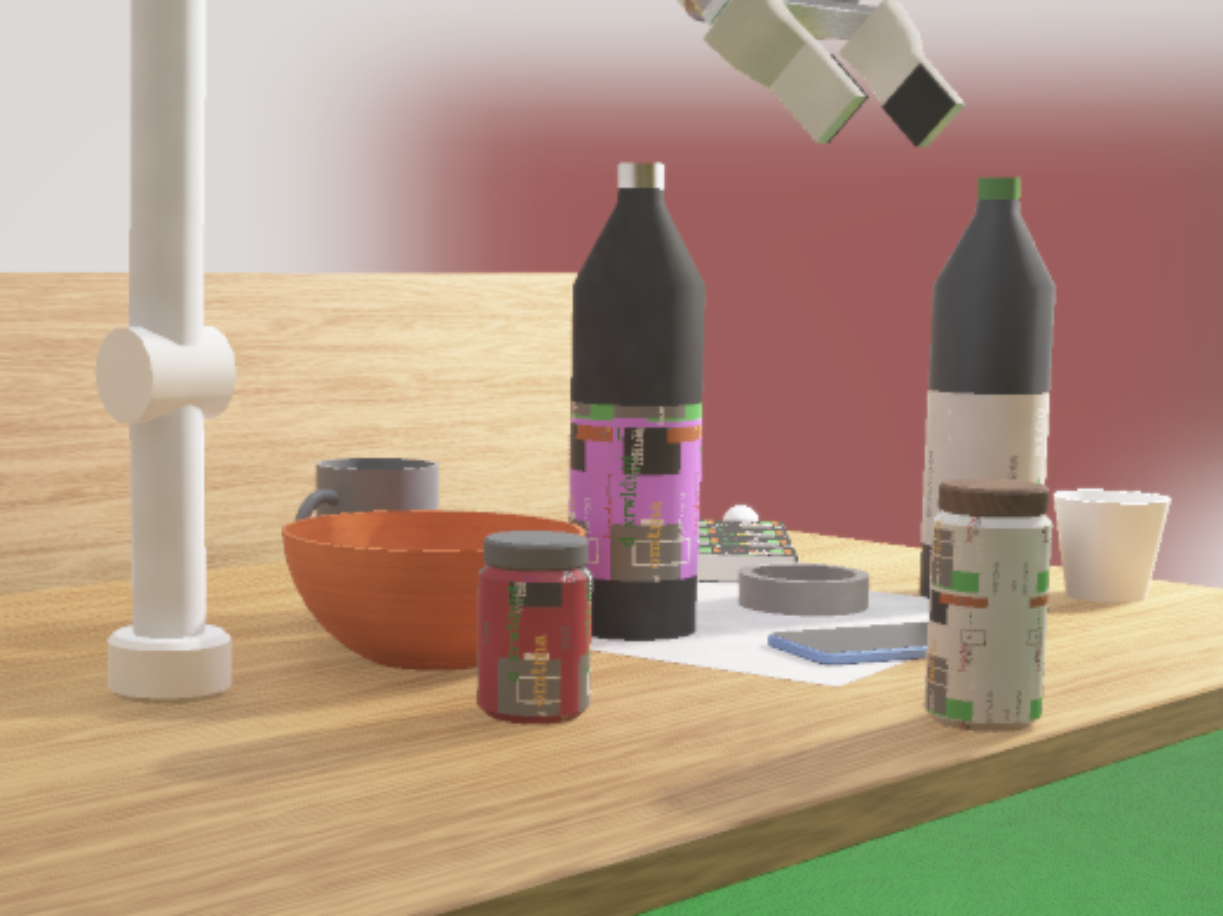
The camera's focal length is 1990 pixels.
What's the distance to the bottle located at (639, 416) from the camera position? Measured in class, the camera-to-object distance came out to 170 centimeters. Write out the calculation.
Depth ≈ 170.0 cm (given)
Answer: 170.0 cm
